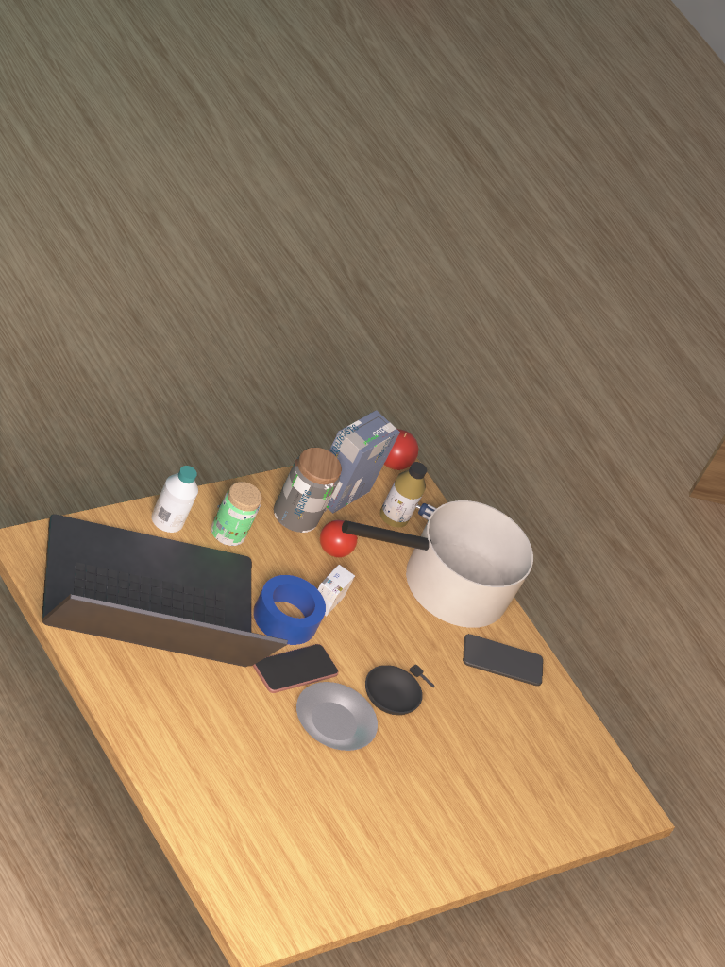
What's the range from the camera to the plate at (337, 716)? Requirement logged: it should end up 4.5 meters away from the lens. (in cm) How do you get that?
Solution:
Real size ≈ 14.3 cm
Endpoints: (298, 697), (375, 735)
Apparent size = √((375 - 298)² + (735 - 697)²) = 86 px
Focal length ≈ 2890 px
Distance = focal length · real size / apparent size = 2890 · 14.3 / 86 = 480.5 cm
